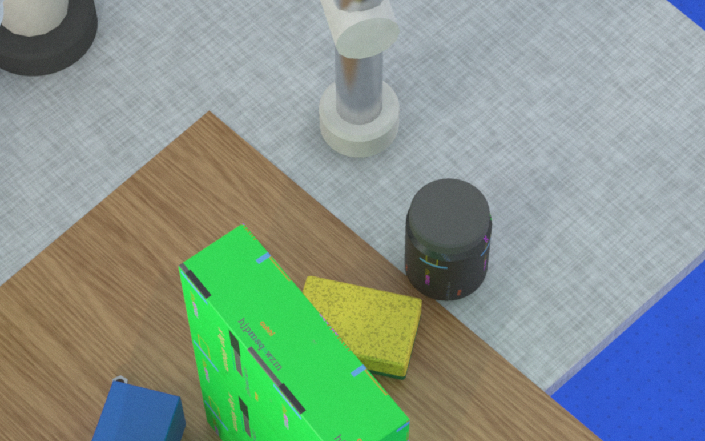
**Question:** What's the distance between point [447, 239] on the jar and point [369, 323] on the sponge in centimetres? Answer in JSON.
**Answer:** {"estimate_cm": 10}

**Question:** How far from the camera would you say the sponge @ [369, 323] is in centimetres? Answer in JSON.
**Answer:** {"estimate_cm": 163}

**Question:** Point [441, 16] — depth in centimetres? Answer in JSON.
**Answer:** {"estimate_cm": 183}

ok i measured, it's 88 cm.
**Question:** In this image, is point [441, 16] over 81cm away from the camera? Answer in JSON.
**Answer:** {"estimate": true}

